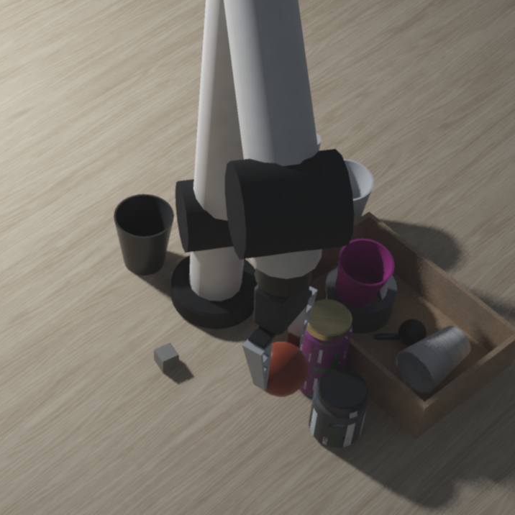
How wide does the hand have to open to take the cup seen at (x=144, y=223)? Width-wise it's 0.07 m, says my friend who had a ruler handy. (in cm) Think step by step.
Actual size ≈ 7.0 cm (as stated)
Answer: 7.0 cm
